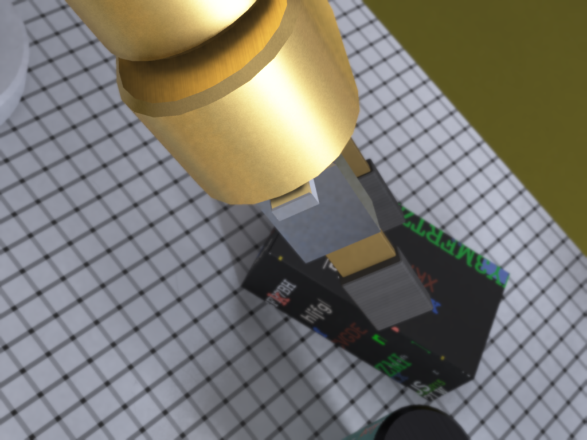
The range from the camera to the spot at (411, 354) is 22.3 in.
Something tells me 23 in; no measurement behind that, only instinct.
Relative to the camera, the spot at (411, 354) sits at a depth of 22.3 in.
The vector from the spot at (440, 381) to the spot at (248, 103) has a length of 16.4 in.
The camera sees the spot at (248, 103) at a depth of 8 in.
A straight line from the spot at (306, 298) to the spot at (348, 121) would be 13.7 in long.
